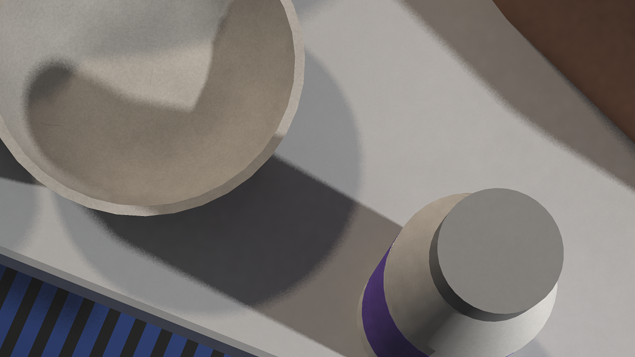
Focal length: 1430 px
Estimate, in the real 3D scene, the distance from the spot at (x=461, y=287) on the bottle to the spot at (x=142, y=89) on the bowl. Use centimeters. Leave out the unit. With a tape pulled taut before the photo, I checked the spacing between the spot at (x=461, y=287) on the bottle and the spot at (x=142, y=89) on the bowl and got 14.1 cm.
14.1
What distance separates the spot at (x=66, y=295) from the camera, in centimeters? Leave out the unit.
123
